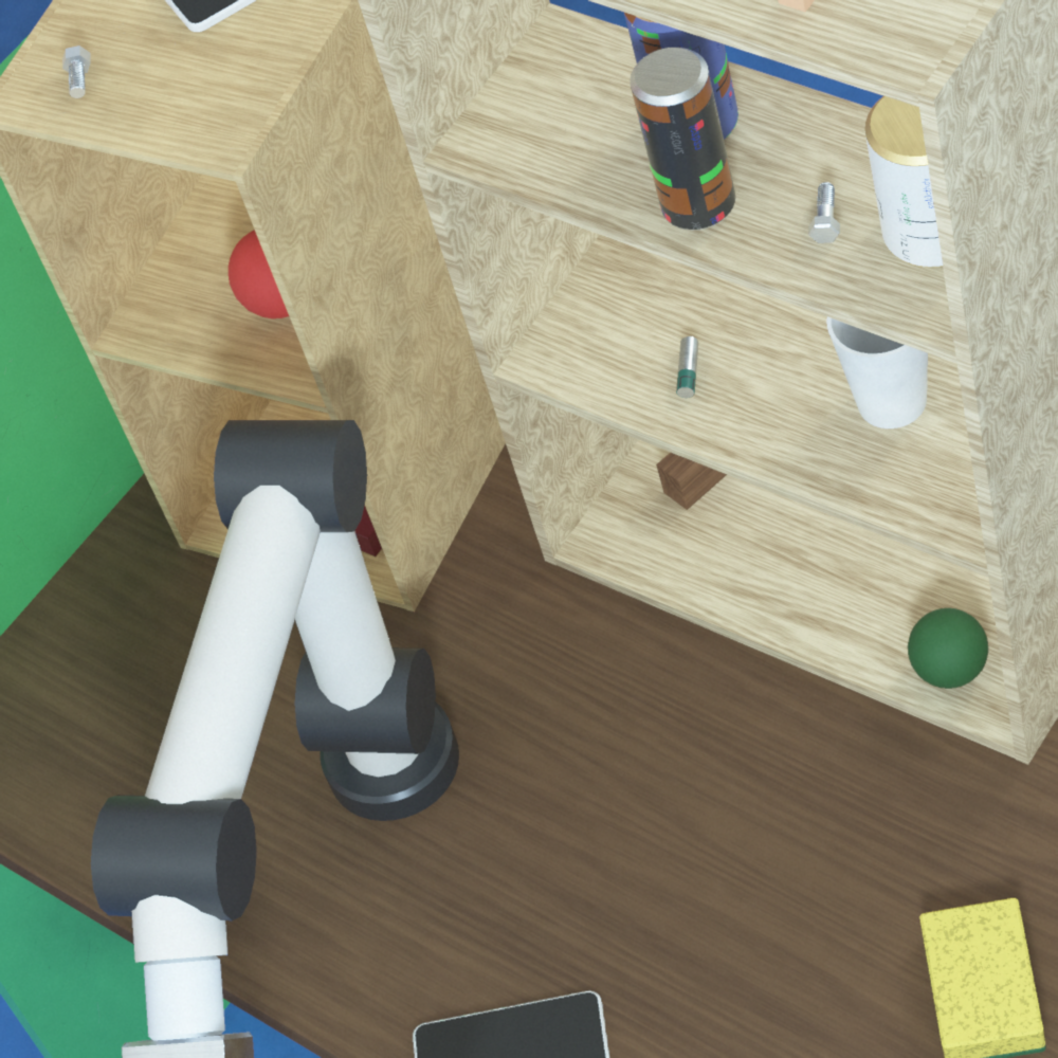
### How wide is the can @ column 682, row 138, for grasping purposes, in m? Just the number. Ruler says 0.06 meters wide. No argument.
0.06

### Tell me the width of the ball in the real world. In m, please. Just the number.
0.07

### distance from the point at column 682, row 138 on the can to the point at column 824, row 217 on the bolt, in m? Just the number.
0.13

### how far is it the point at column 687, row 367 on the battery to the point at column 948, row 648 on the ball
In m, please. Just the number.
0.35

